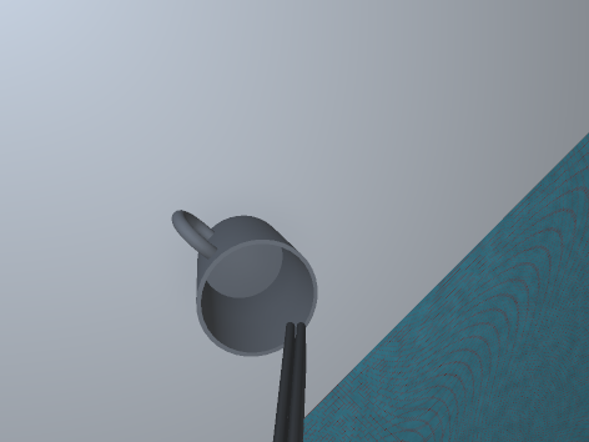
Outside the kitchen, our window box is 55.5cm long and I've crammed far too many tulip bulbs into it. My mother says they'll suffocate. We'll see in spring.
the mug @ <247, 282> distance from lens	35cm.
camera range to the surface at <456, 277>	157.4cm.
